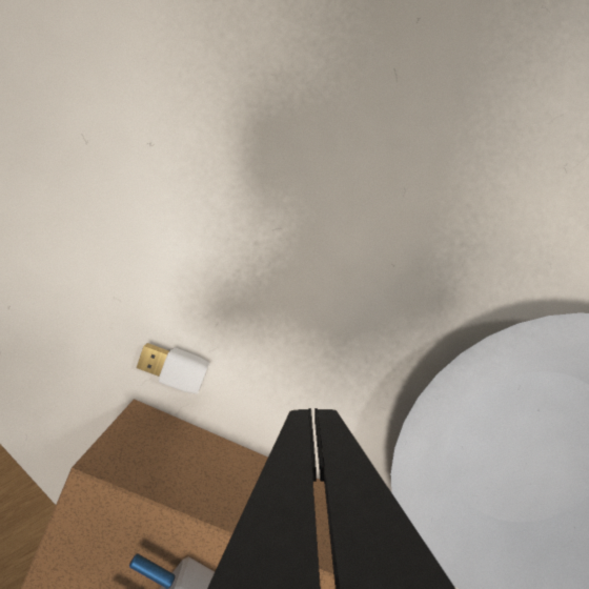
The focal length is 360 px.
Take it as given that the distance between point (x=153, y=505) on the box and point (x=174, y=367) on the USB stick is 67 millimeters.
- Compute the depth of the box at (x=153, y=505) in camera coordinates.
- 157 millimeters.
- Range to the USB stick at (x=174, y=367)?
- 199 millimeters.
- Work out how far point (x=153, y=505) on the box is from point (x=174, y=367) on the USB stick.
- 67 millimeters.
